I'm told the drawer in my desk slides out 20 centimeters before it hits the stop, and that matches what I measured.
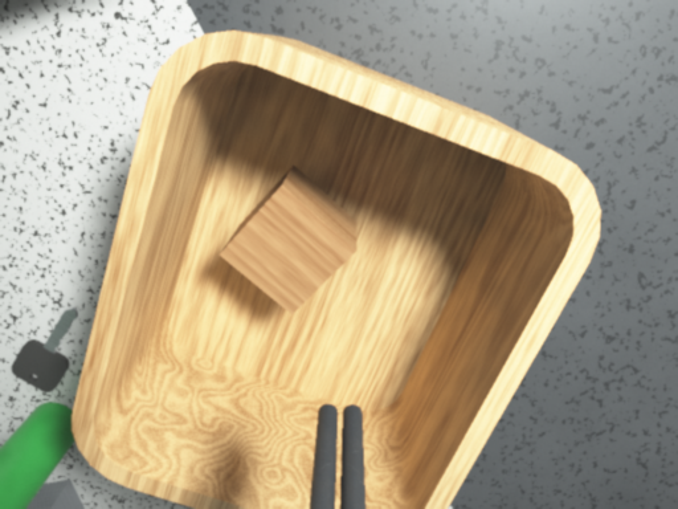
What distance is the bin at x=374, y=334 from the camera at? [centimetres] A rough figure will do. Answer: 26 centimeters
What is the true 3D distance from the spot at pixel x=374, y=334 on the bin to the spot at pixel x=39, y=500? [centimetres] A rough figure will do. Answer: 20 centimeters
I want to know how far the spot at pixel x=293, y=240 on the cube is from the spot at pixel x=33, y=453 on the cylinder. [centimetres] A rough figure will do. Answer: 16 centimeters
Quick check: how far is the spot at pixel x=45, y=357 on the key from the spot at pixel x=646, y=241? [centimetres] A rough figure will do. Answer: 29 centimeters
